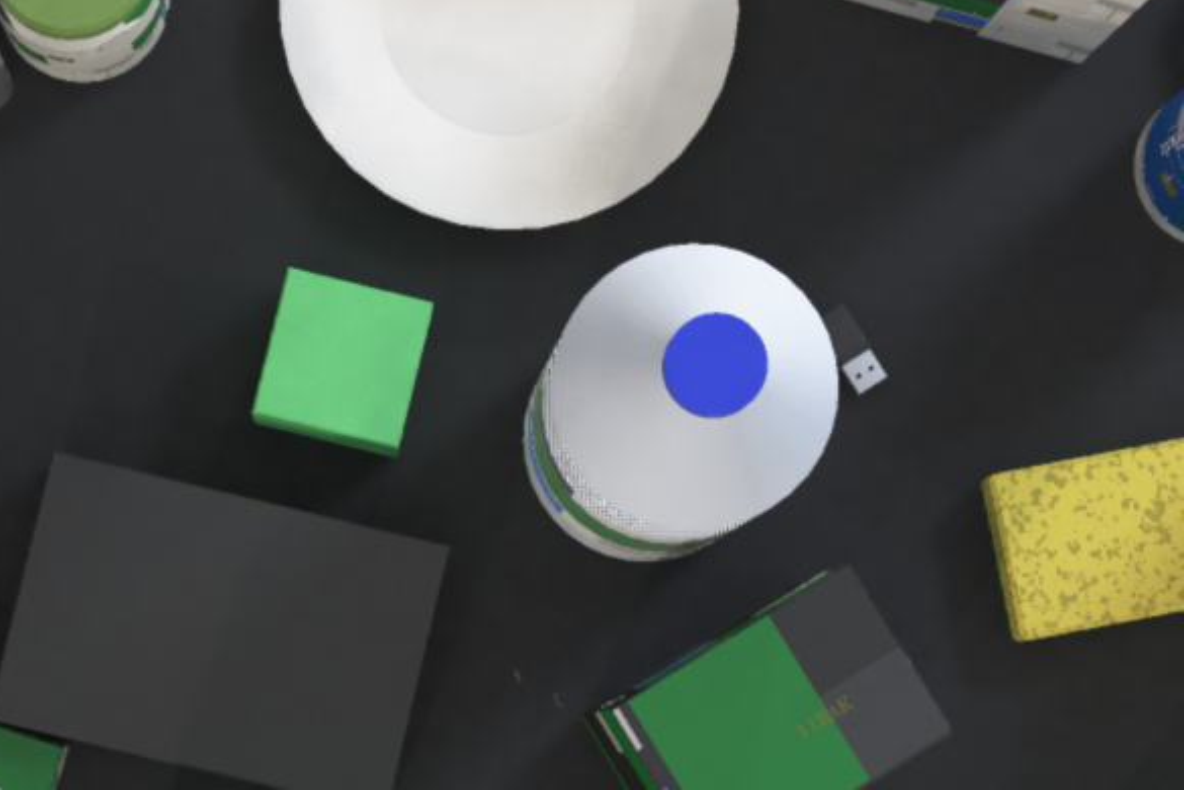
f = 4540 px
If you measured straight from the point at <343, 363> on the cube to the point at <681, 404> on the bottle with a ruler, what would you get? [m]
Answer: 0.27 m
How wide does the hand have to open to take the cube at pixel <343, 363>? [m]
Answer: 0.05 m
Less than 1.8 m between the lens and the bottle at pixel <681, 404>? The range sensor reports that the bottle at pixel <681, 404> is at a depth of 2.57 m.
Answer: no
